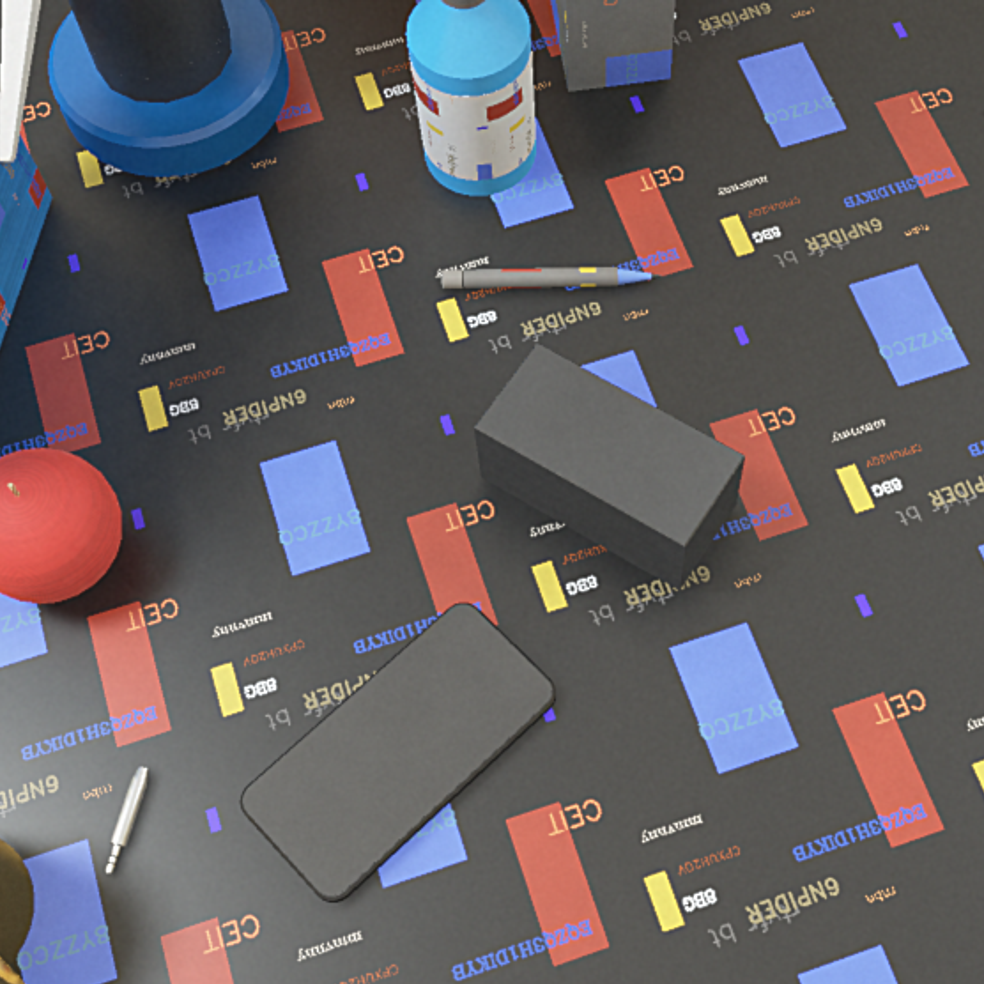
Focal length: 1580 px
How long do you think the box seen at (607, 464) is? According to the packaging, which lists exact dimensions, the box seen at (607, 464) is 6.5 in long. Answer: 6.5 in
